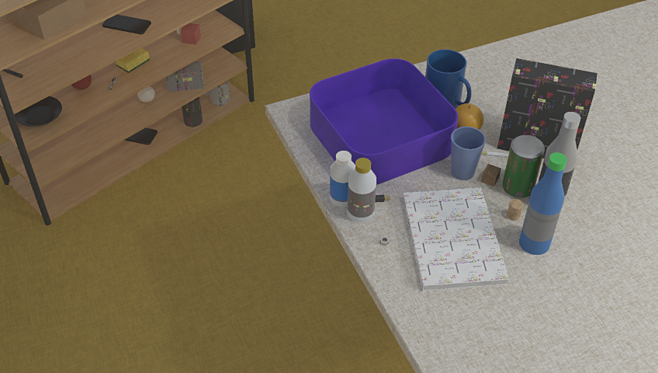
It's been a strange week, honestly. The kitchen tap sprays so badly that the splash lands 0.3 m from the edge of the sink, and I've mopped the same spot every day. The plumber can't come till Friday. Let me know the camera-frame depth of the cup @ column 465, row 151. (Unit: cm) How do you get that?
Real size: about 10.8 cm
Edges: (468, 127), (468, 179)
Size in pixels = 179 - 127 = 52 px
Focal length: about 850 px
Depth = focal length * real size / size in pixels = 850 * 10.8 / 52 = 176.5 cm
